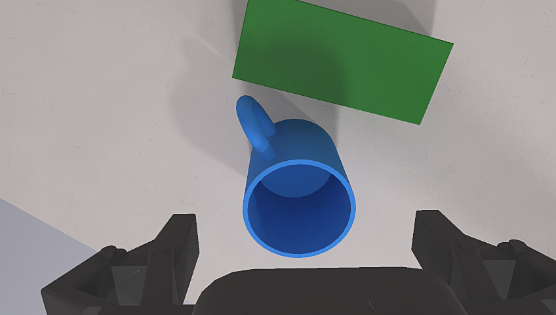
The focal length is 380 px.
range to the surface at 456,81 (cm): 27.7
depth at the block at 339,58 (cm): 23.4
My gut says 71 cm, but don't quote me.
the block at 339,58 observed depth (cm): 23.4
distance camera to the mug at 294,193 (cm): 30.8
